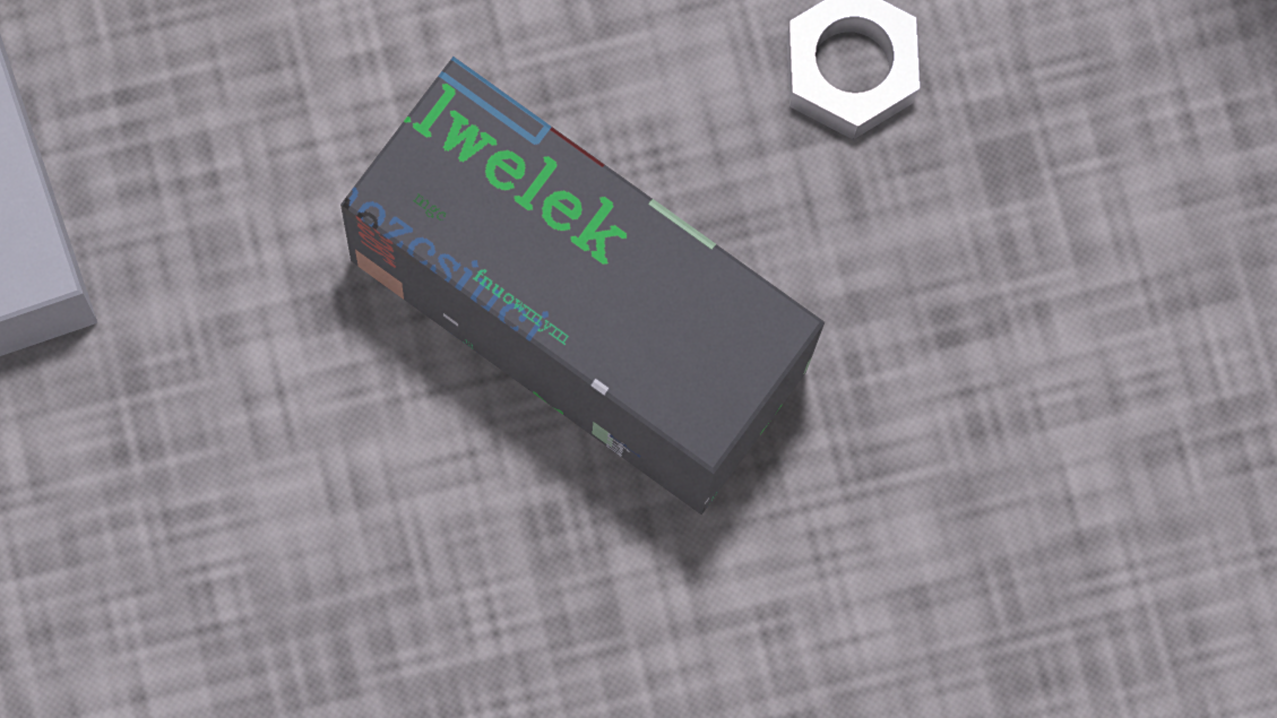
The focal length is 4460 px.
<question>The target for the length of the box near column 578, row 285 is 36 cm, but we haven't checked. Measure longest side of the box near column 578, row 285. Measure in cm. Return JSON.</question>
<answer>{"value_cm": 9.3}</answer>
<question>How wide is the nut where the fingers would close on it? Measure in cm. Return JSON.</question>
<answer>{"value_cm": 2.9}</answer>
